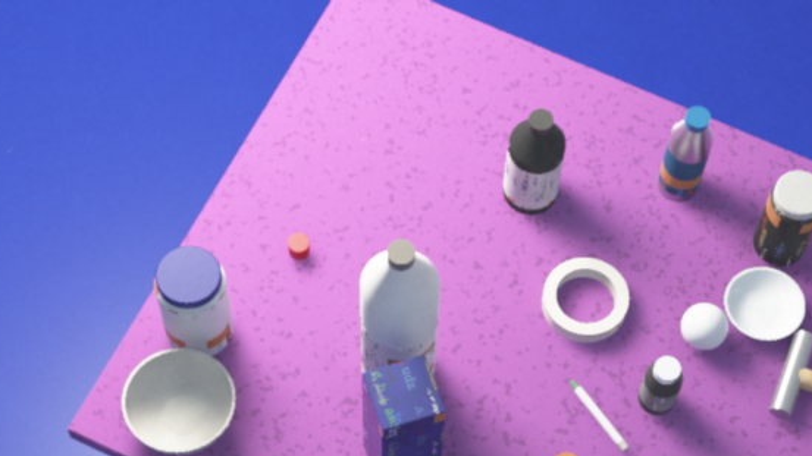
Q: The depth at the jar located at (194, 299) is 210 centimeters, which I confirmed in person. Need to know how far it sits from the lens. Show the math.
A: Depth ≈ 210.0 cm, as given
No estimate is needed, so the answer is 210.0 cm.
